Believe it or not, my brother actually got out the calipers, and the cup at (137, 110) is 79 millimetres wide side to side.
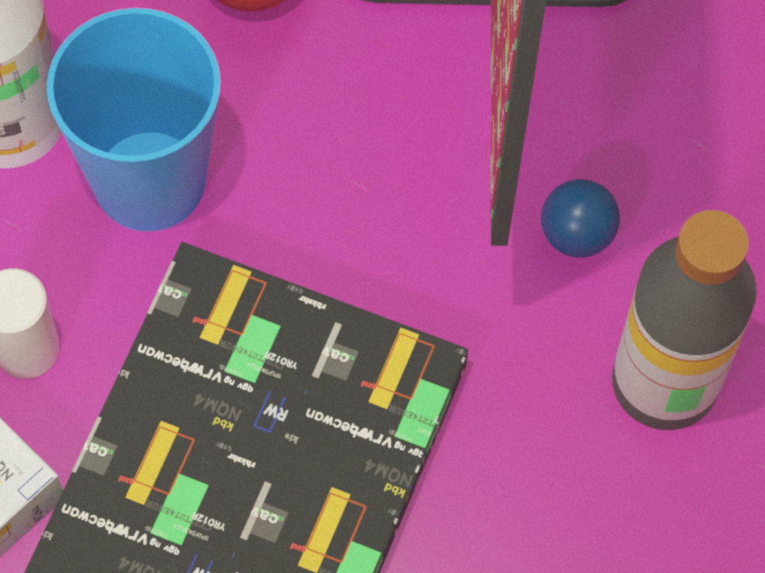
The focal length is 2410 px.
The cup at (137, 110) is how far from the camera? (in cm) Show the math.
Physical size = 7.9 cm (from the question)
Endpoints: (72, 153), (219, 77)
Size in the image = sqrt((219 - 72)^2 + (153 - 77)^2) = 165 px
Depth = focal length * physical size / size in the image = 2410 * 7.9 / 165 = 115.4 cm
